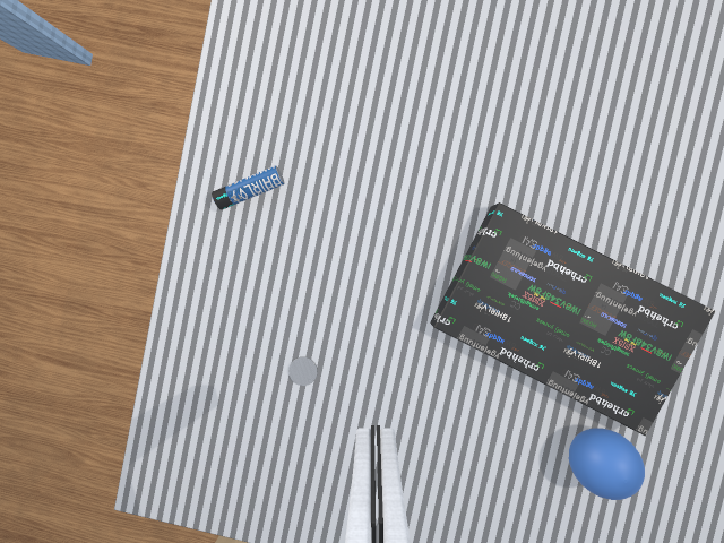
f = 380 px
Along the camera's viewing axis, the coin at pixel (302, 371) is 281 mm out.
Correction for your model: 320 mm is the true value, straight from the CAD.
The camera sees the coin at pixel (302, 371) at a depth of 320 mm.
